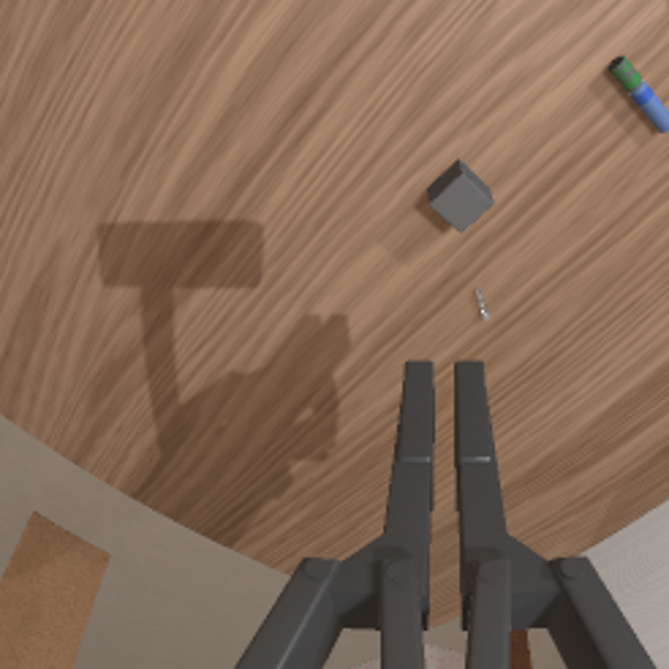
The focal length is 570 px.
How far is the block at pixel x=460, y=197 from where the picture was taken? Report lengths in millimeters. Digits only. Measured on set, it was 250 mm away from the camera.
250
